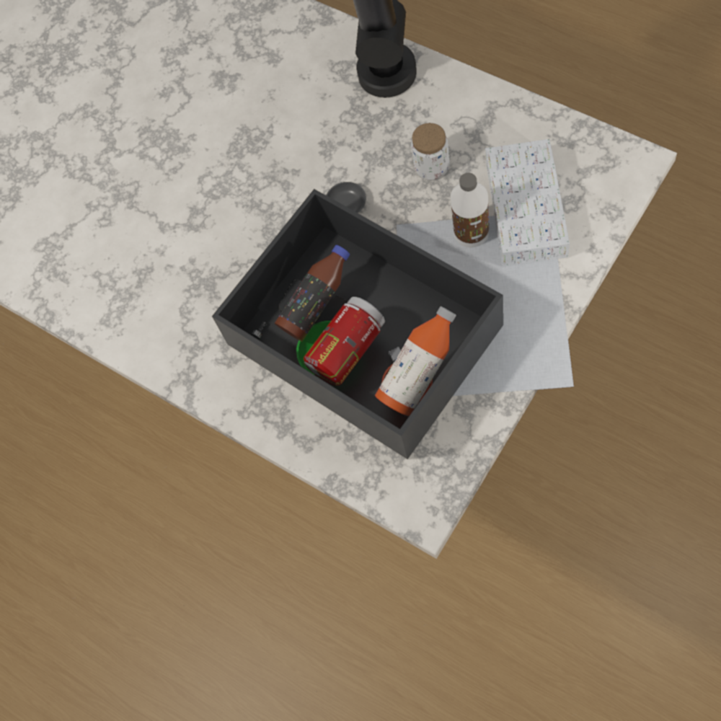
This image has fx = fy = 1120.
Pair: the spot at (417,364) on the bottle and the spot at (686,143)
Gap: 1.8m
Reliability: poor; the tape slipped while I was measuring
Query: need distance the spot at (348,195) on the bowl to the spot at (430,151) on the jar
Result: approximately 0.19m
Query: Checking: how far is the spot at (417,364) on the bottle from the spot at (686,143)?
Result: approximately 1.66m
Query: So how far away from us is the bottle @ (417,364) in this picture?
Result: approximately 1.85m
